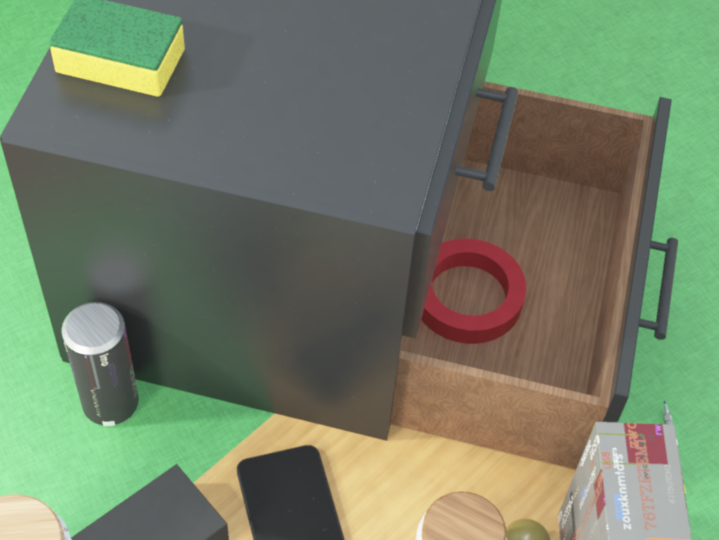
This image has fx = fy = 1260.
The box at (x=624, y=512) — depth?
Roughly 954 millimetres
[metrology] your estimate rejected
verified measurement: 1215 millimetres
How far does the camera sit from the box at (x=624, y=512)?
1215 millimetres
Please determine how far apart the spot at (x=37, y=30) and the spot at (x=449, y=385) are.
Roughly 888 millimetres
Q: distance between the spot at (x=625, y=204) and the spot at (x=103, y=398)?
Roughly 682 millimetres
